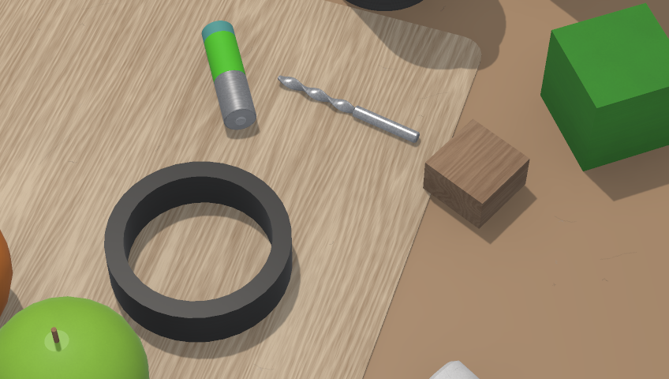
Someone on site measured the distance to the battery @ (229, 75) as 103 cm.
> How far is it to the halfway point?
51.5 cm.
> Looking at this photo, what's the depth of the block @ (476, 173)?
Approximately 98.2 cm.
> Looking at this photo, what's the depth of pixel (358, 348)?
Approximately 94.4 cm.
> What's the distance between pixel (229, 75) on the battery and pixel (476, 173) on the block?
Approximately 16.6 cm.
